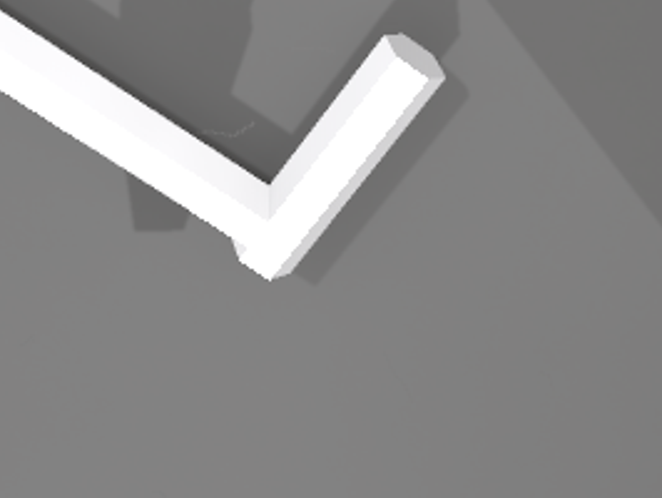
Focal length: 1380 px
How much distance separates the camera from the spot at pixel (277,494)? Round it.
0.18 meters
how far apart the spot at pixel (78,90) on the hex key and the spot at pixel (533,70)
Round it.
0.05 meters
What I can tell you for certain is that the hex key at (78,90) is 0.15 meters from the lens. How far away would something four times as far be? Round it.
0.6 meters
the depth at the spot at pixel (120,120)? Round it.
0.15 meters
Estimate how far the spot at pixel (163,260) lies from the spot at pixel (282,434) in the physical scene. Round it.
0.03 meters
